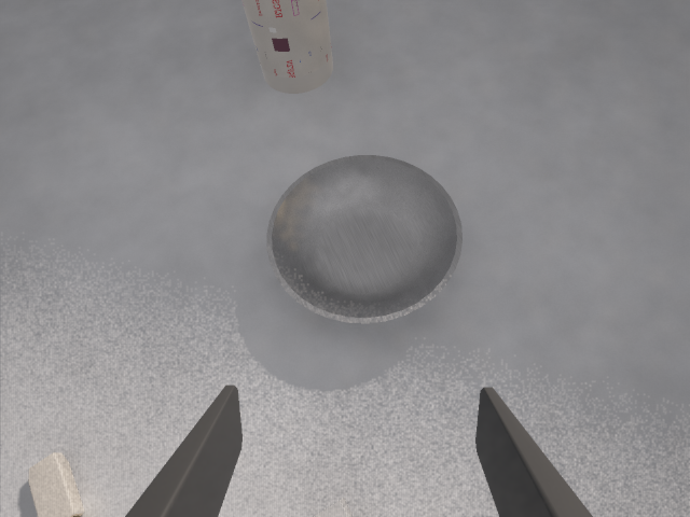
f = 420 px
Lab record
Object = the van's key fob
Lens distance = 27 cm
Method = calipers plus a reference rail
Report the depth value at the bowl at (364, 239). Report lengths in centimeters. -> 25.7 centimetres
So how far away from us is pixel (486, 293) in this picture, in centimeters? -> 23.9 centimetres
